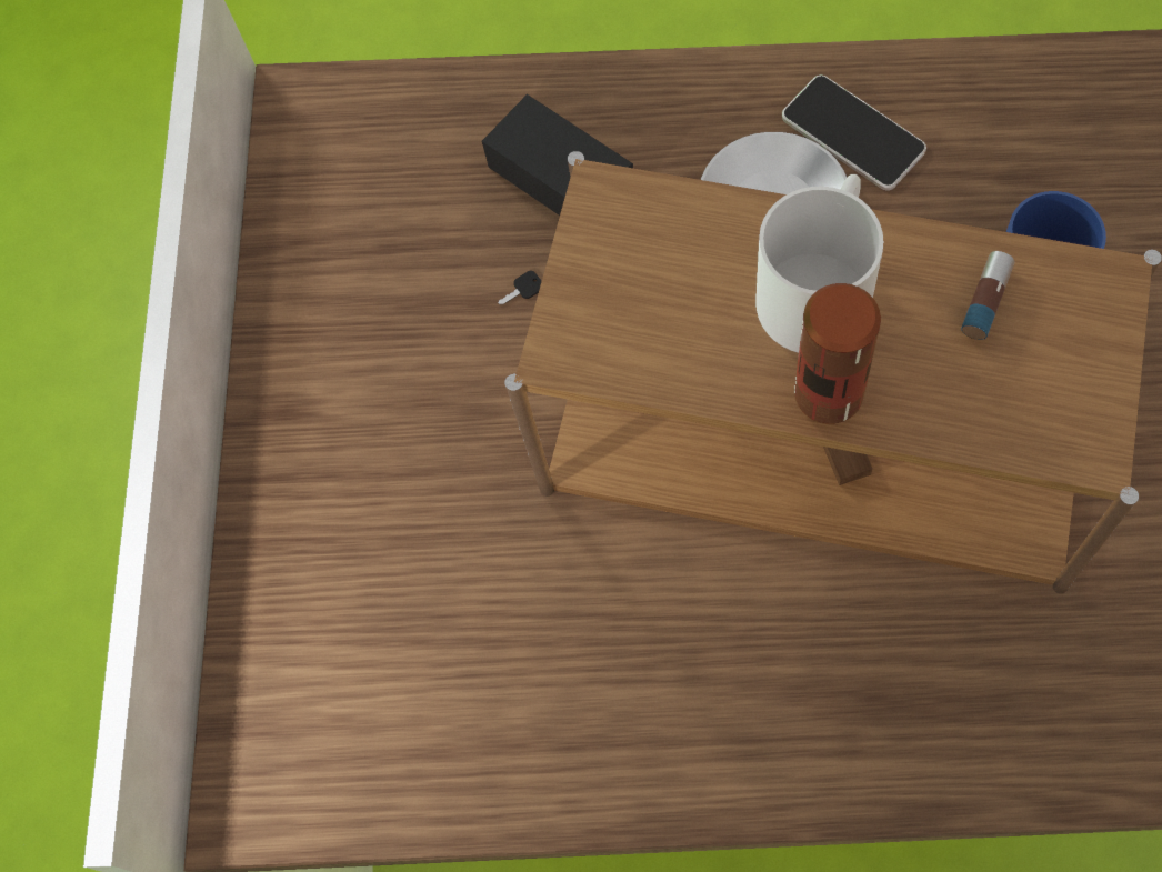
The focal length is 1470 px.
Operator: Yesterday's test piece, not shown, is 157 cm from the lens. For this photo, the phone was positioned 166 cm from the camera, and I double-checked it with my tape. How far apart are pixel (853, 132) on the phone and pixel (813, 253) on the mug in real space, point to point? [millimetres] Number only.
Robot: 406
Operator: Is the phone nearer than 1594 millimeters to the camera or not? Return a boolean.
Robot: false
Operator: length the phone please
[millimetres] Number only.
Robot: 156
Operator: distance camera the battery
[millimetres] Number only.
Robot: 1264
